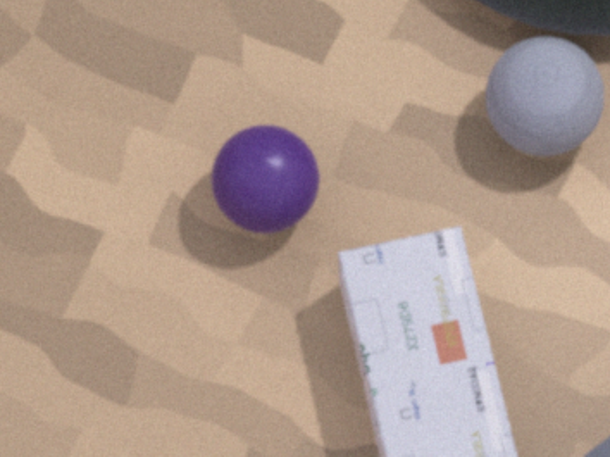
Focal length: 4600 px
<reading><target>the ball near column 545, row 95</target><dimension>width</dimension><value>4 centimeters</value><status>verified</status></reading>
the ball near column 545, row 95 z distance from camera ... 156 centimeters.
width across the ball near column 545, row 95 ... 4 centimeters.
